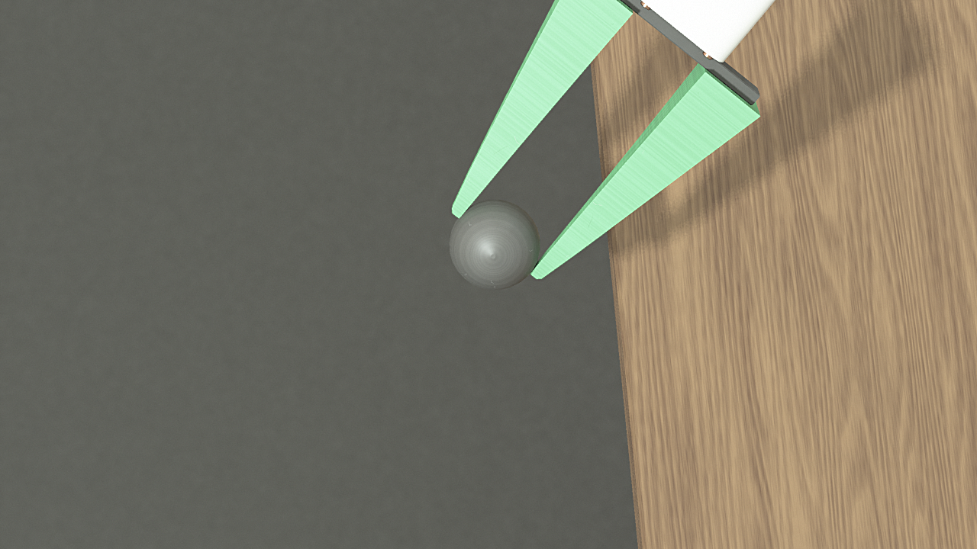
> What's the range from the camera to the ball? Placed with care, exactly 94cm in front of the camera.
94cm
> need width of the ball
3.3cm
